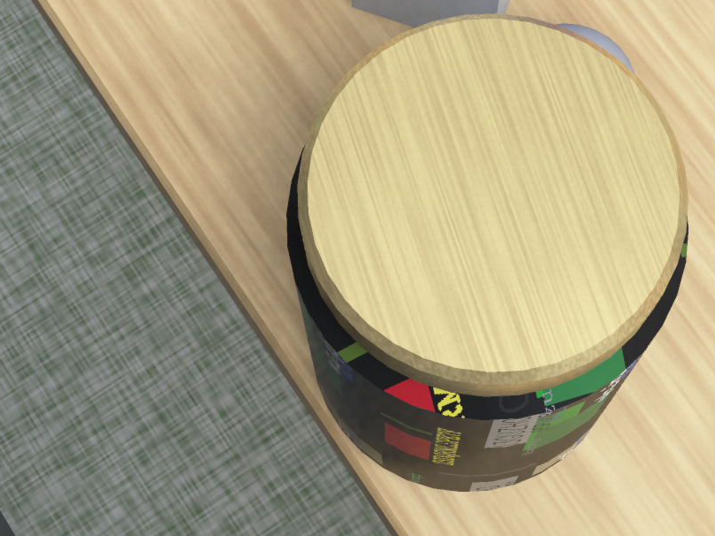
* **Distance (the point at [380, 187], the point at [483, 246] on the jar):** 0.023 metres.
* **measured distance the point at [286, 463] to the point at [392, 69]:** 0.914 metres.
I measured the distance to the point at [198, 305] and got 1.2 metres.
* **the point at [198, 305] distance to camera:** 1.2 metres.
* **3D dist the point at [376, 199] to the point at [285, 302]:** 0.127 metres.
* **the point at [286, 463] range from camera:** 1.166 metres.
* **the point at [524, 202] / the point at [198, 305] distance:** 0.923 metres.
